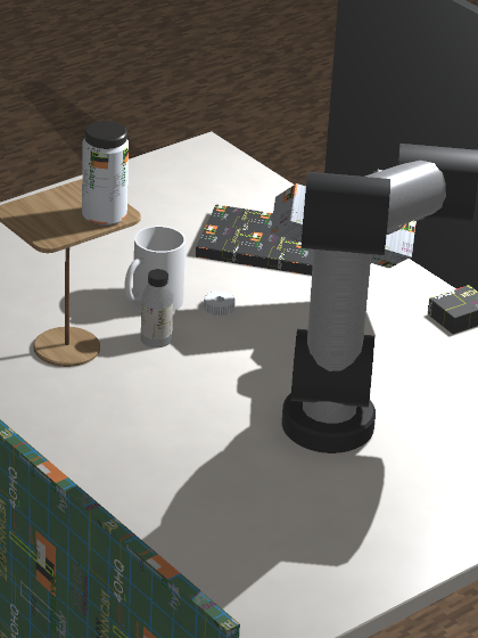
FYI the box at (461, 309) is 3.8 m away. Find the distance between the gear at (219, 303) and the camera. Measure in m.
3.81 m

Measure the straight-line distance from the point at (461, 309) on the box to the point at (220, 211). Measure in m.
0.53 m

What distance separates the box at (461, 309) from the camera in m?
3.8 m

